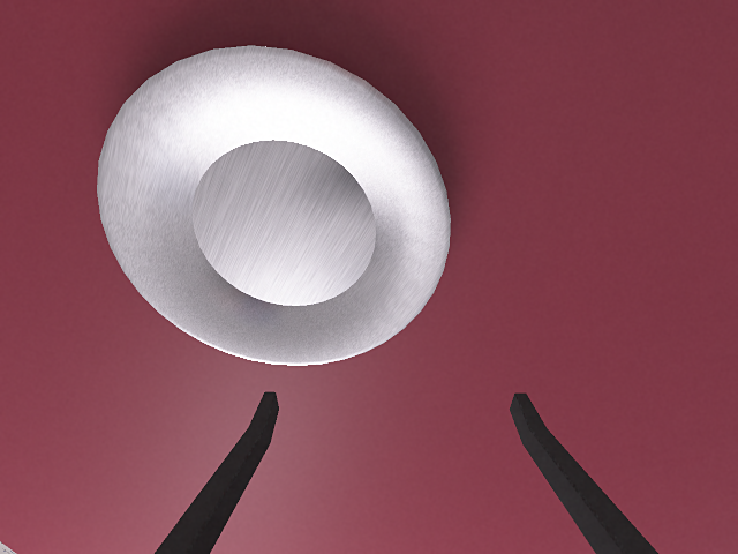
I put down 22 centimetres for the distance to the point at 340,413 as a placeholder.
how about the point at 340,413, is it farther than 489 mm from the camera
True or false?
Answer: false
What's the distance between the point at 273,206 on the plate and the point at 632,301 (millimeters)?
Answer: approximately 243 mm
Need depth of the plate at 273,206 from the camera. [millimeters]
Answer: approximately 201 mm
